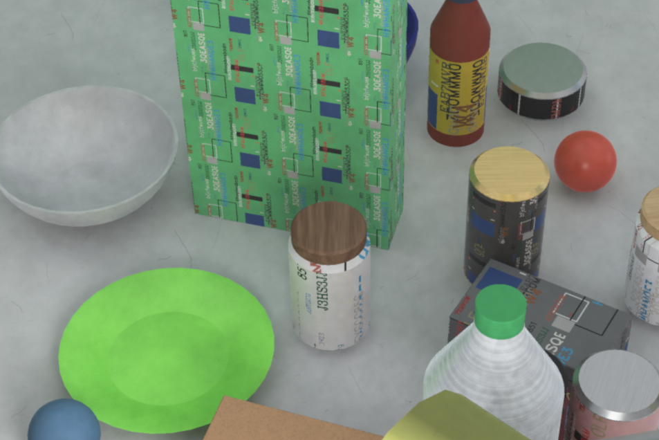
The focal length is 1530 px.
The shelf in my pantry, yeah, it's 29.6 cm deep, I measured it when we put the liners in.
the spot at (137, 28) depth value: 160.2 cm
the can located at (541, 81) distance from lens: 147.3 cm
